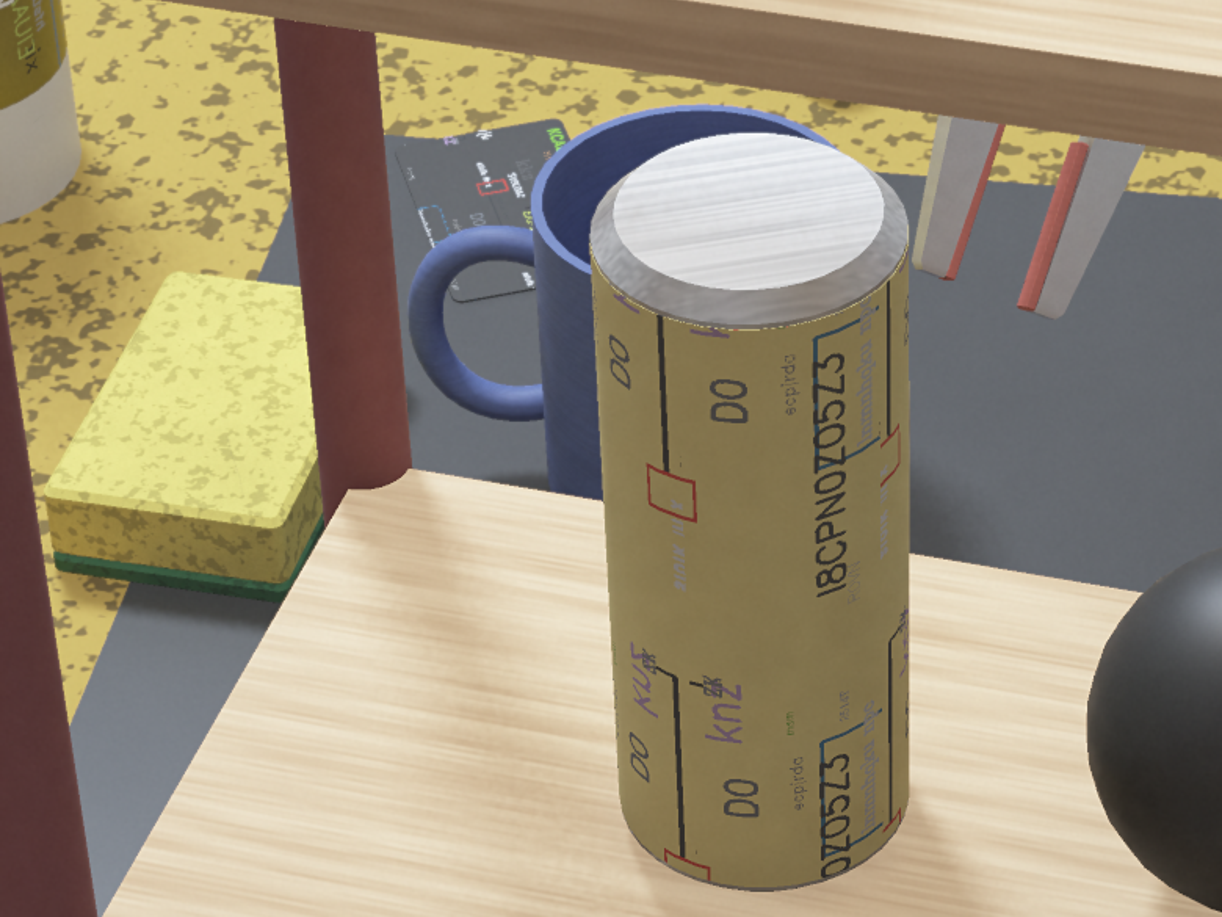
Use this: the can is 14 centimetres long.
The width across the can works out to 5 centimetres.
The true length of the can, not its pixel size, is 14 centimetres.
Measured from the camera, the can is 78 centimetres away.
